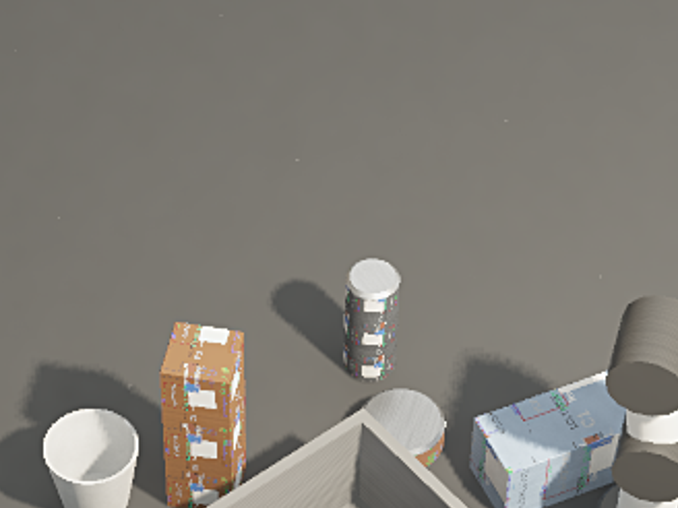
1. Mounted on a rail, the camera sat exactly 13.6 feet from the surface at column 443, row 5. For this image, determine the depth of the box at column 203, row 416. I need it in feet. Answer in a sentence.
Along the camera's viewing axis, the box at column 203, row 416 is 10.8 feet out.
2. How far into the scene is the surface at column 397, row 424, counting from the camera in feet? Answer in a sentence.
Seen from the camera, the surface at column 397, row 424 lies at a depth of 11.5 feet.
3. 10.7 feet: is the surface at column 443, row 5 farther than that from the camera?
yes
